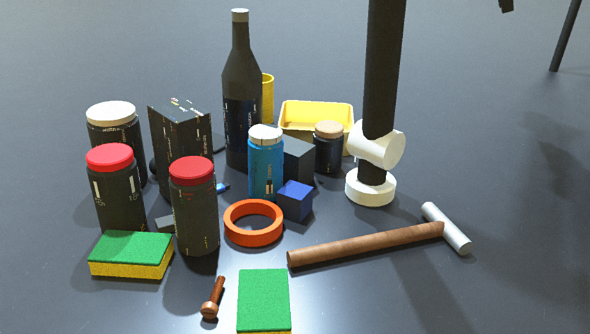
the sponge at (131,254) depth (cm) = 64
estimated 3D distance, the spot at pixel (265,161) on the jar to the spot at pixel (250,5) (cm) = 169
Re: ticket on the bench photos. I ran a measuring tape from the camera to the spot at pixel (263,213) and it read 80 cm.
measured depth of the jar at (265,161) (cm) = 78
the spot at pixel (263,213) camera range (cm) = 80
